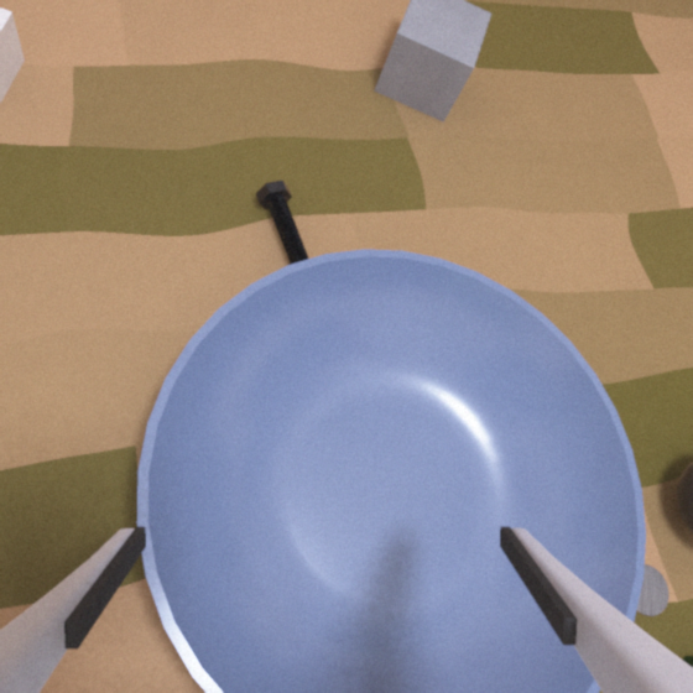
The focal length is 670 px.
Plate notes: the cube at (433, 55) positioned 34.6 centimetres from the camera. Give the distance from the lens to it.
34.6 centimetres
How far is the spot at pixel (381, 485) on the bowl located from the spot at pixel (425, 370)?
~5.8 centimetres
